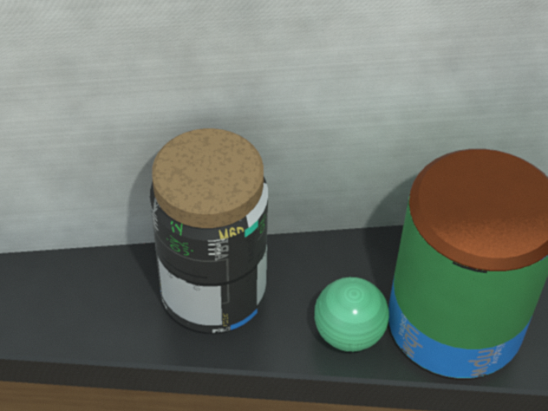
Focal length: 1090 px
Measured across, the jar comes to 6 centimeters.
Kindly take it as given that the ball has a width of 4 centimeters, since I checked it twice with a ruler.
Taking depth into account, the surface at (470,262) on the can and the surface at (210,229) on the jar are 13 centimeters apart.
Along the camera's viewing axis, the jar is 56 centimeters out.
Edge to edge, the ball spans 4 centimeters.
